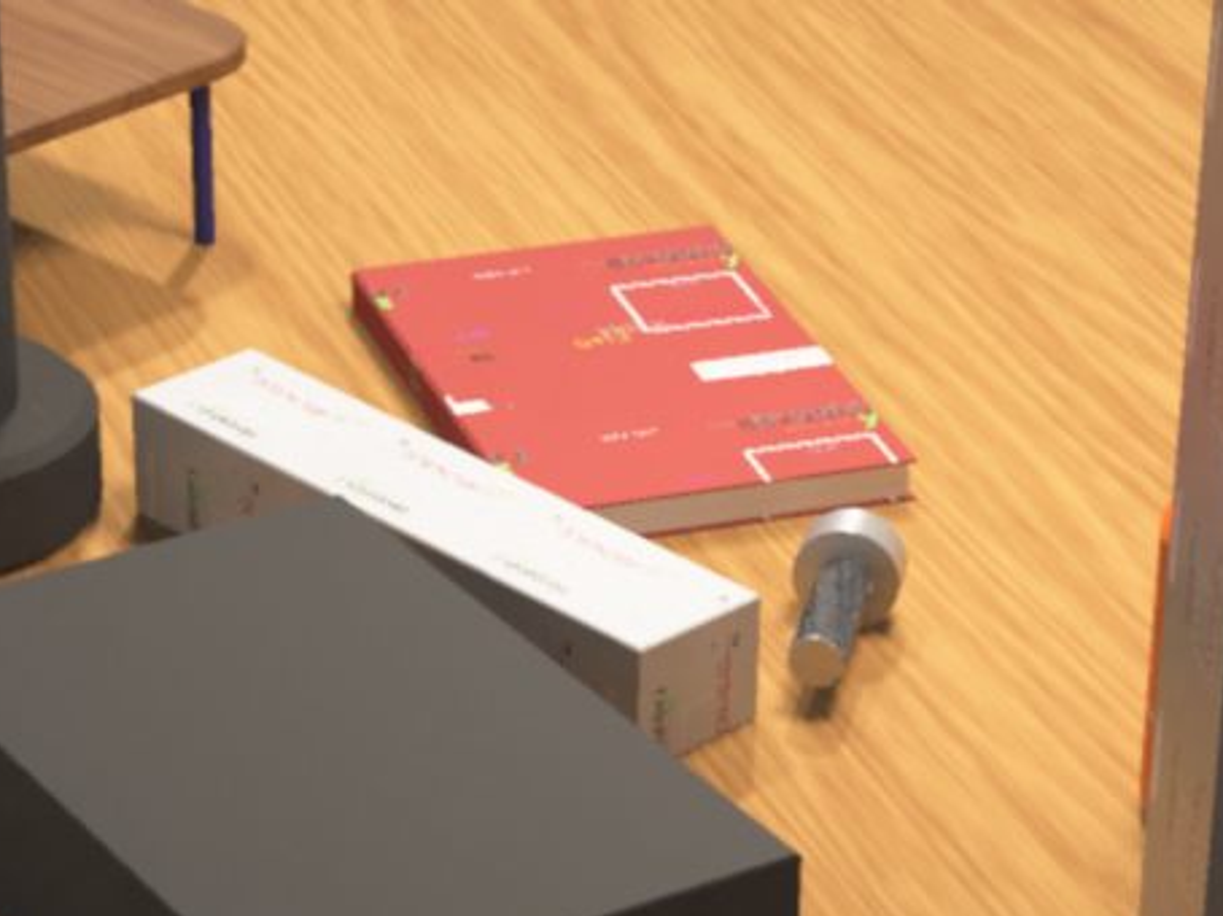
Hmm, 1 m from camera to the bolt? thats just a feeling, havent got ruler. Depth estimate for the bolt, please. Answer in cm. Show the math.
Actual span ≈ 2.7 cm
Edge pixels: (792, 583), (884, 614)
Span in the image = √((884 − 792)² + (614 − 583)²) = 97 px
Focal length ≈ 4930 px
Distance from the camera = focal length × actual span / span in the image = 4930 × 2.7 / 97 = 137.2 cm
